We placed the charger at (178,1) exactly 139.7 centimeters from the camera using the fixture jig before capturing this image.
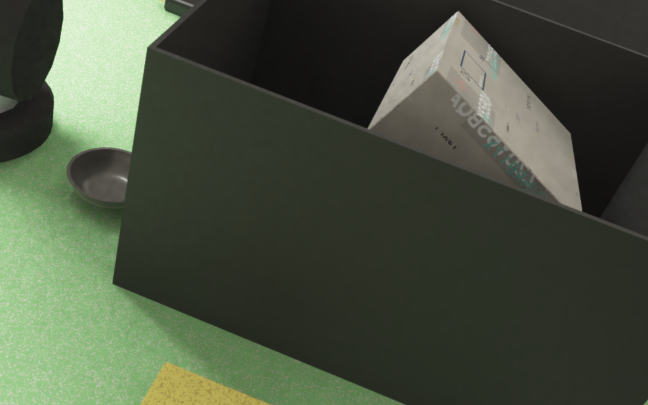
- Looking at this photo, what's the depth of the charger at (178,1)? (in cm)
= 139.7
